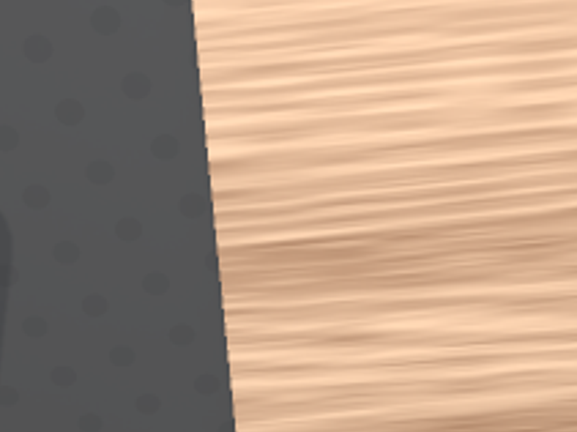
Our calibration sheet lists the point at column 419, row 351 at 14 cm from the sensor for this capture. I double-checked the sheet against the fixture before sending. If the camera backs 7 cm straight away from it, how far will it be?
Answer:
21 cm
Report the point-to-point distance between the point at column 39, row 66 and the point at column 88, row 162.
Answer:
1.3 cm
